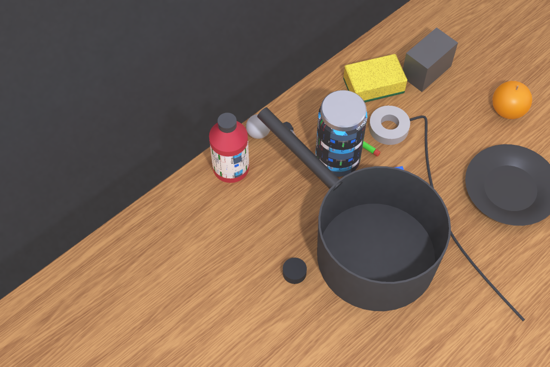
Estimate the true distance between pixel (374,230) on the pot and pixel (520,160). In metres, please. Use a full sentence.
A string stretched from pixel (374,230) on the pot to pixel (520,160) would measure 0.29 m.
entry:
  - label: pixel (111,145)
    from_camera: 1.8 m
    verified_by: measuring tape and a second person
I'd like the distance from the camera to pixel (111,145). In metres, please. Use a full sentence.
Relative to the camera, pixel (111,145) sits at a depth of 1.8 m.
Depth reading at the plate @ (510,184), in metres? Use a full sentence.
Relative to the camera, the plate @ (510,184) sits at a depth of 1.44 m.
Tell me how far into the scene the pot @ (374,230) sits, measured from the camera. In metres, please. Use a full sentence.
The z-distance from the camera to the pot @ (374,230) is 1.4 m.
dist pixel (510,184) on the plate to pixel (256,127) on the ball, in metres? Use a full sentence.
The straight-line distance between pixel (510,184) on the plate and pixel (256,127) on the ball is 0.44 m.
